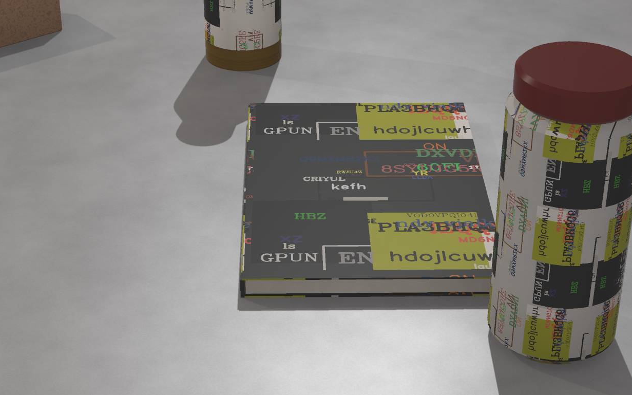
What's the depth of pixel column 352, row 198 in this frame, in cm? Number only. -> 72.8
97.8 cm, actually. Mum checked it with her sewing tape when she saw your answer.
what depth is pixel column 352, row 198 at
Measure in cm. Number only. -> 97.8
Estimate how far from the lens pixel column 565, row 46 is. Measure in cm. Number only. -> 79
